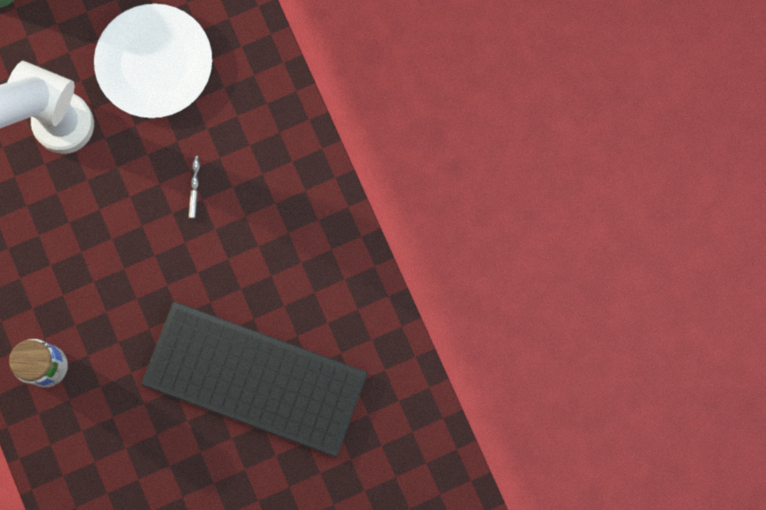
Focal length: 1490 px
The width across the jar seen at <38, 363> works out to 0.06 m.
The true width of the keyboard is 0.13 m.
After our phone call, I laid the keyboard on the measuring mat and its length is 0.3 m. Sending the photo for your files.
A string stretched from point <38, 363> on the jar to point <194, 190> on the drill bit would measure 0.35 m.
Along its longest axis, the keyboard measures 0.3 m.
